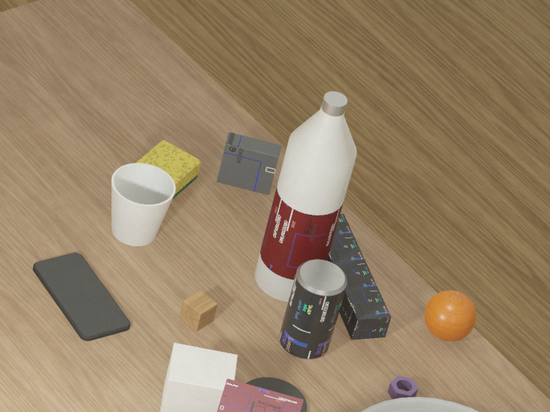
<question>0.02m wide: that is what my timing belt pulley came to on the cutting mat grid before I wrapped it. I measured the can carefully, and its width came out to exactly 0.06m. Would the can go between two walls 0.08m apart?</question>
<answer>yes</answer>
